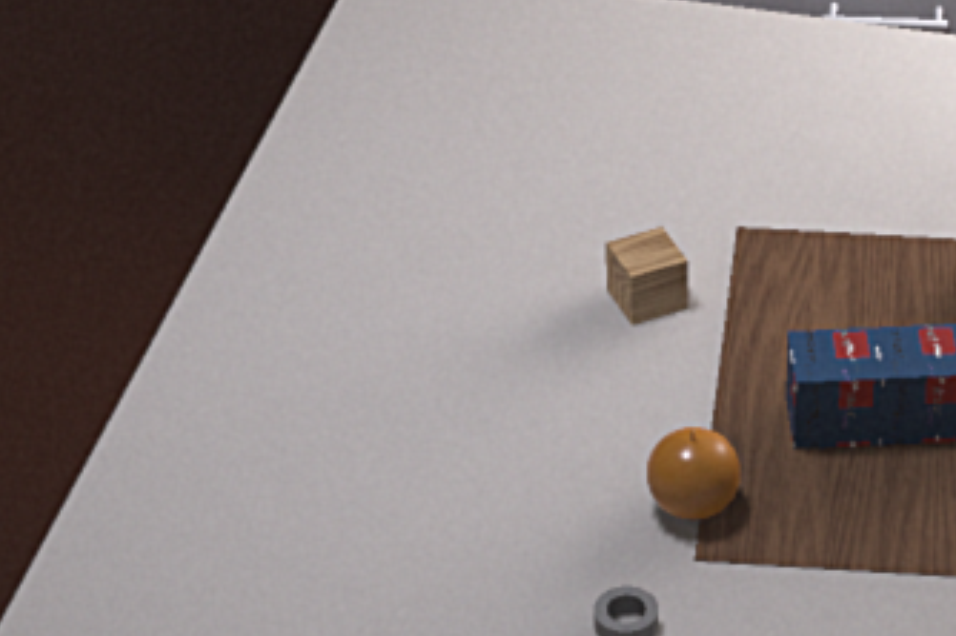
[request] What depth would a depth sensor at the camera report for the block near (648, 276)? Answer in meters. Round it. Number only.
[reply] 2.9
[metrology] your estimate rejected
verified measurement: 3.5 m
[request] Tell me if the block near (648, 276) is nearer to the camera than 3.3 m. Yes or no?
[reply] no
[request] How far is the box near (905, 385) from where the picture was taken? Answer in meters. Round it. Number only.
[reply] 3.3
